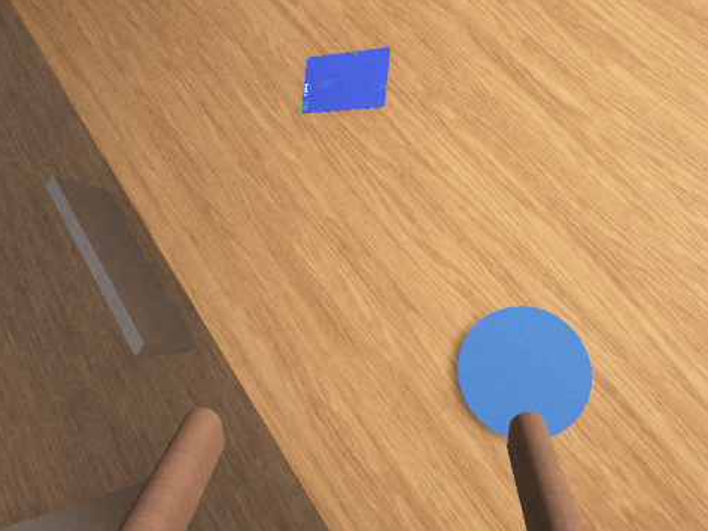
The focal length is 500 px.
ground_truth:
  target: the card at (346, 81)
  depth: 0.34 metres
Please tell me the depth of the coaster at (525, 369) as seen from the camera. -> 0.261 metres
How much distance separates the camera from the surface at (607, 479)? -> 0.239 metres
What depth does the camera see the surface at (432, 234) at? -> 0.298 metres
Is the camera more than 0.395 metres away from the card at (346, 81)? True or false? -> False
